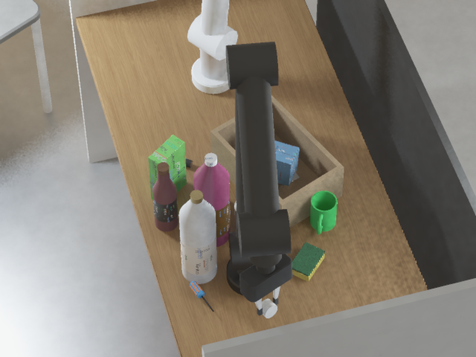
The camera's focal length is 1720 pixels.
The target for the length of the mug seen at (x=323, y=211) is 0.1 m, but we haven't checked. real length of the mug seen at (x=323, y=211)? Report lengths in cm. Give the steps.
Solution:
Depth ≈ 435.6 cm
Opposite edges: (323, 190), (323, 231)
Size in pixels = 231 − 190 = 41 px
Physical size = depth × size in pixels ÷ focal length = 435.6 × 41 ÷ 1720 = 10.4 cm
